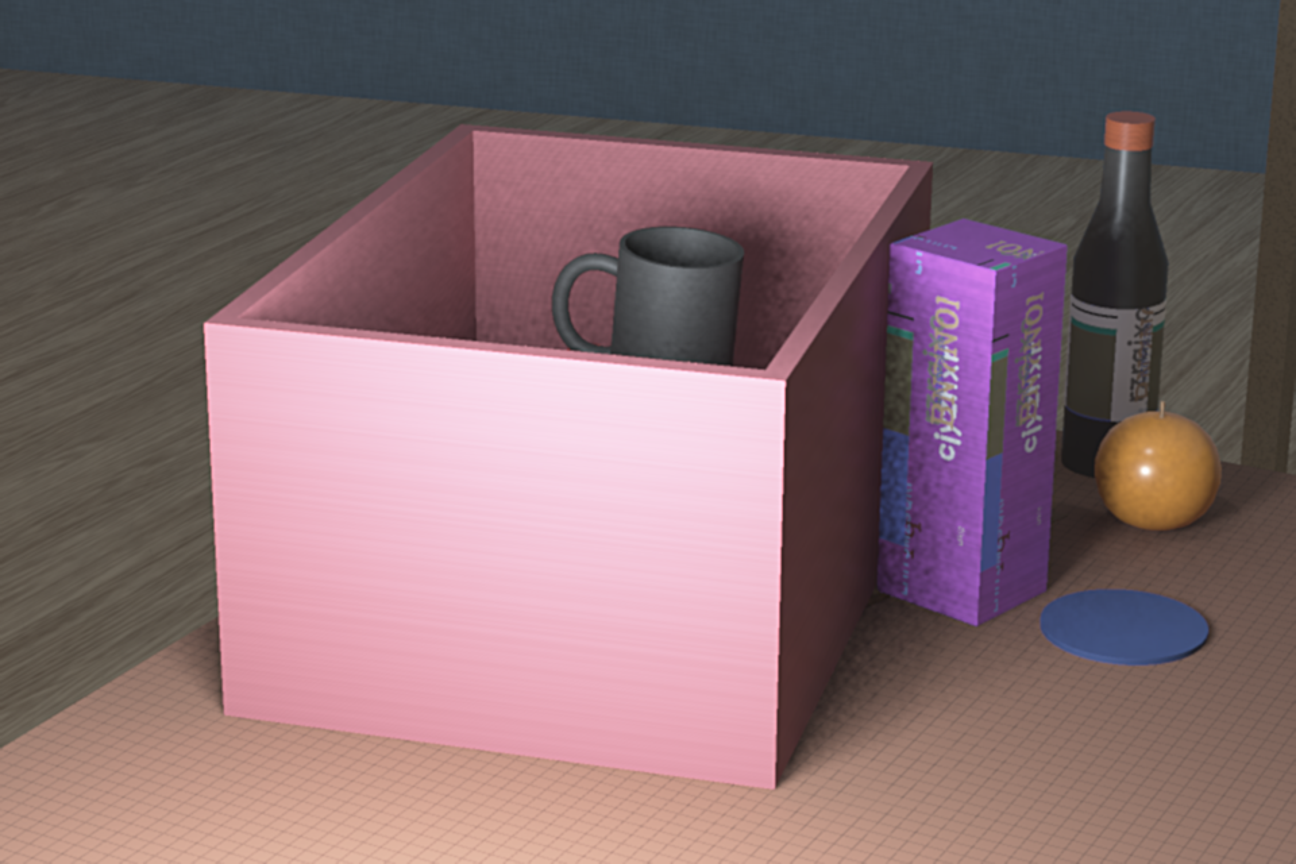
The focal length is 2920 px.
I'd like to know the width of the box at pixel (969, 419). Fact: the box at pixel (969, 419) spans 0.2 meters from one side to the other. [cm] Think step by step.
Physical size ≈ 20.0 cm, as given
So the width is 20.0 cm.
